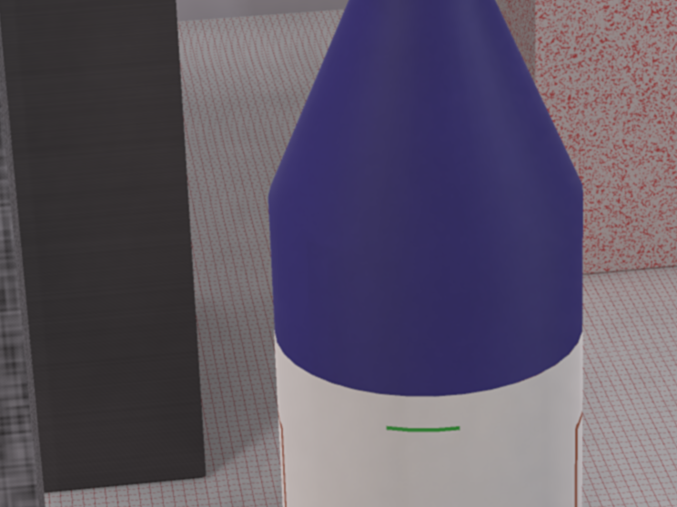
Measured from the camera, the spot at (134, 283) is 2.432 metres away.
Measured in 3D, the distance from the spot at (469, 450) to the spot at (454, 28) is 0.1 metres.
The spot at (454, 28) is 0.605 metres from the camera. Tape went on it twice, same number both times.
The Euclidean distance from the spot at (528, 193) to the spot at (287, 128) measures 2.72 metres.
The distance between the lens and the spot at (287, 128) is 3.327 metres.
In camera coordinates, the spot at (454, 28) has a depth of 0.605 metres.
